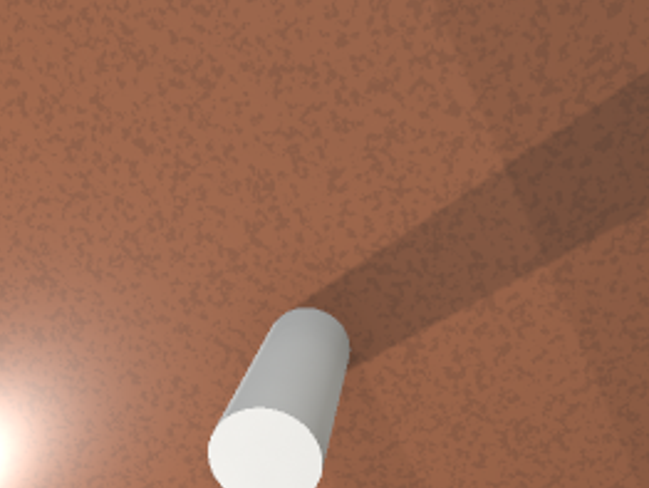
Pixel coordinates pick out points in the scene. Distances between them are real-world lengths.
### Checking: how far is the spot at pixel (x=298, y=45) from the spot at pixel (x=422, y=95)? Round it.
~5 cm

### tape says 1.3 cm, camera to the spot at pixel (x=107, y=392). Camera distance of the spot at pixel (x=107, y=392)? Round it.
It looks closer to 30 cm, so I'd double-check that 1.3 cm.

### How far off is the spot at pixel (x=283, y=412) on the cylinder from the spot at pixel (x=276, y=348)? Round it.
Roughly 5 cm in a straight line.

